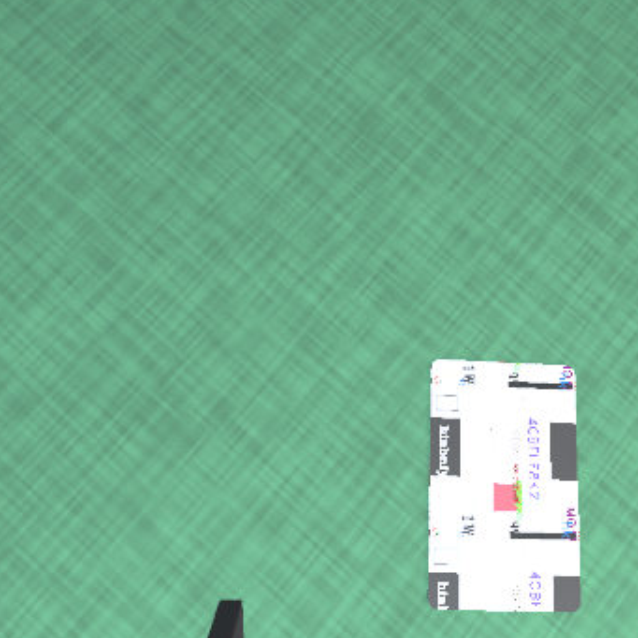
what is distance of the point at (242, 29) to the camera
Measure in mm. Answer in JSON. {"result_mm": 316}
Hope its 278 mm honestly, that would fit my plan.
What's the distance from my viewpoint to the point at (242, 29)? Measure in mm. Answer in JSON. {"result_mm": 316}
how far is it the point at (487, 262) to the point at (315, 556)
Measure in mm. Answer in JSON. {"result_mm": 124}
